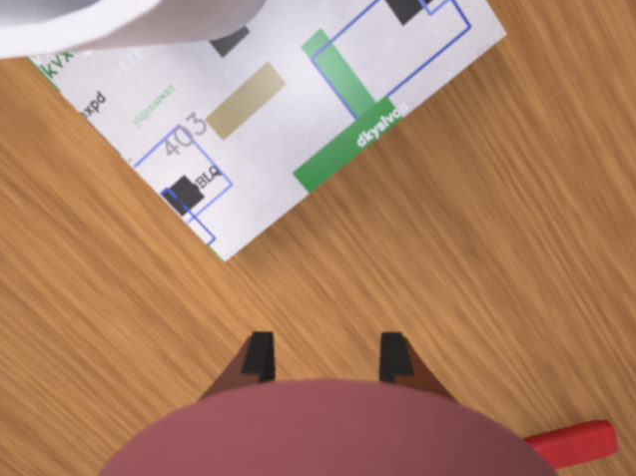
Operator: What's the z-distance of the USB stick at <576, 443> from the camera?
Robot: Approximately 185 mm
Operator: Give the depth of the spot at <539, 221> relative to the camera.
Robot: Approximately 160 mm
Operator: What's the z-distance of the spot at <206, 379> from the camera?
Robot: Approximately 185 mm
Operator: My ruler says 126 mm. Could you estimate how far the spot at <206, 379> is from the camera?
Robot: 126 mm
